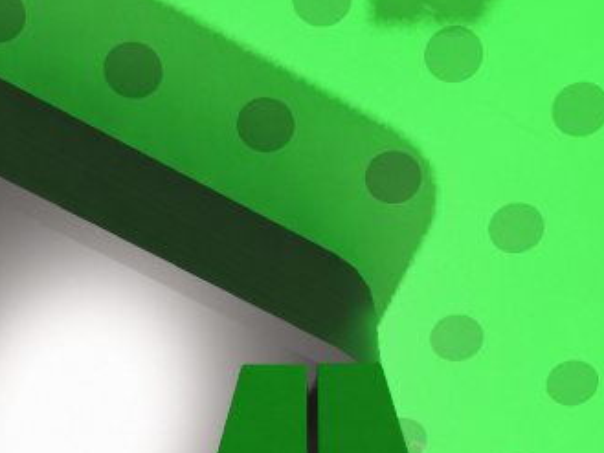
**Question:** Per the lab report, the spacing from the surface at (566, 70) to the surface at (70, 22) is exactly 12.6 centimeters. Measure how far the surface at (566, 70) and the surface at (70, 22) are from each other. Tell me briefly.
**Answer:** It comes to 12.6 centimeters.

